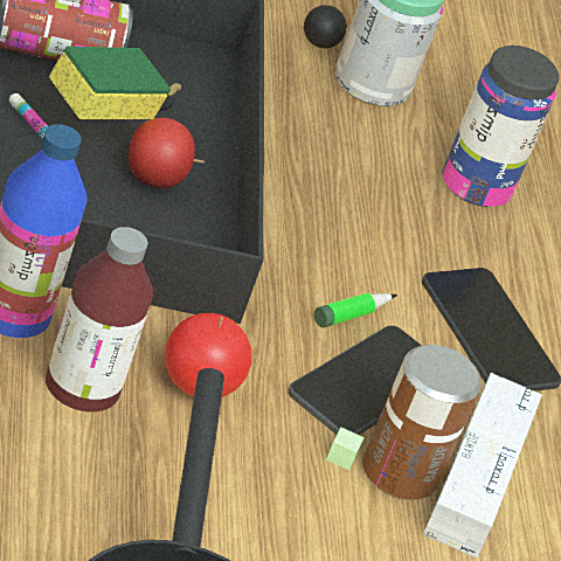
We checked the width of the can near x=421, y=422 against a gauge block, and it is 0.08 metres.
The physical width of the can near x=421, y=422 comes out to 0.08 metres.
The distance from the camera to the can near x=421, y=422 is 2.74 metres.
